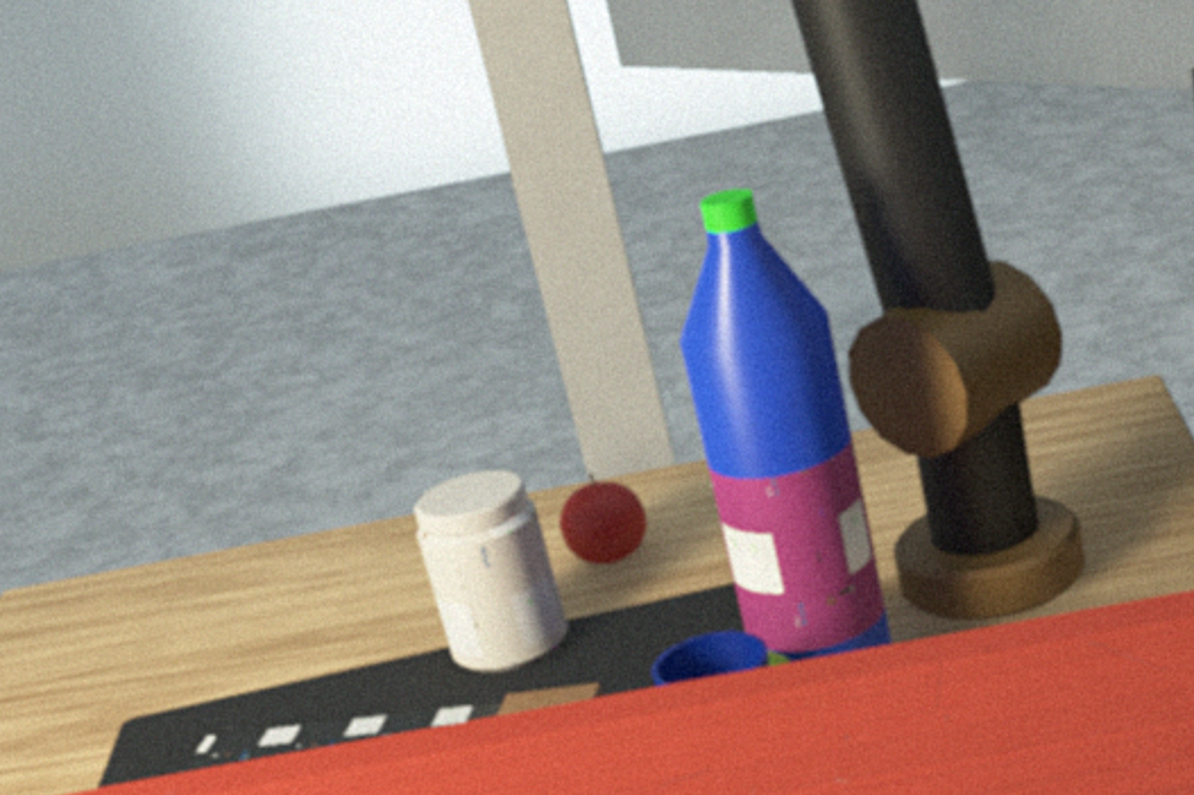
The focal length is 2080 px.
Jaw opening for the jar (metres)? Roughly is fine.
Around 0.08 m, I'd say.
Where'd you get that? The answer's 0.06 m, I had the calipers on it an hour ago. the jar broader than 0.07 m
no
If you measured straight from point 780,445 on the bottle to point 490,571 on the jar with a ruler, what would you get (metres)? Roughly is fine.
Straight line: 0.2 m.
